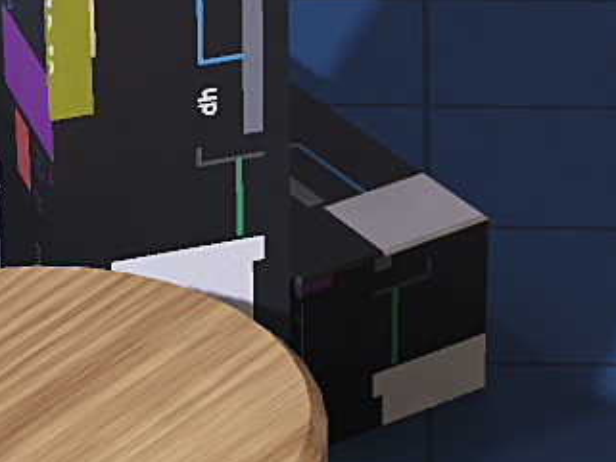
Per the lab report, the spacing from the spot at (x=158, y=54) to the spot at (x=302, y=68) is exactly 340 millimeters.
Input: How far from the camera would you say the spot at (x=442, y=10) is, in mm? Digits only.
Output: 836
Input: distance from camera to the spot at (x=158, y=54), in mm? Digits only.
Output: 473
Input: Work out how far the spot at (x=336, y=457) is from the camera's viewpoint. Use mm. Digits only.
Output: 679
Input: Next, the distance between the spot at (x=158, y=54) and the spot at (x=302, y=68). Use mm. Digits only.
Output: 340
